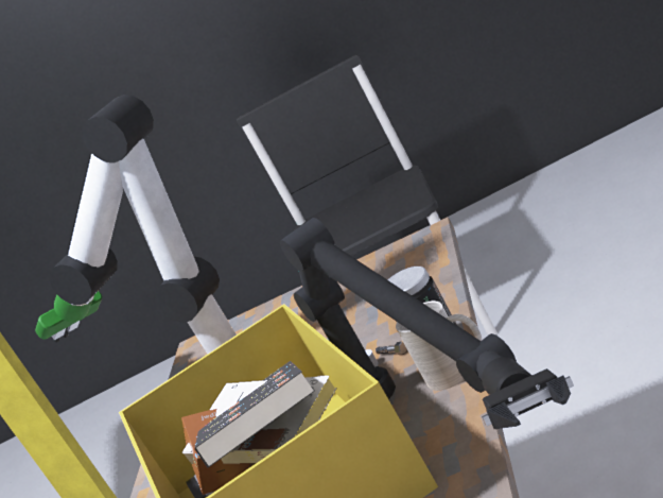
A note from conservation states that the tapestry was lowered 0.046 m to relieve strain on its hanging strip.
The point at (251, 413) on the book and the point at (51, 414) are 1.7 m apart.
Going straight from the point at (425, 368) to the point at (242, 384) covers 0.3 m.
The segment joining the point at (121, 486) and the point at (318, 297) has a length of 2.2 m.
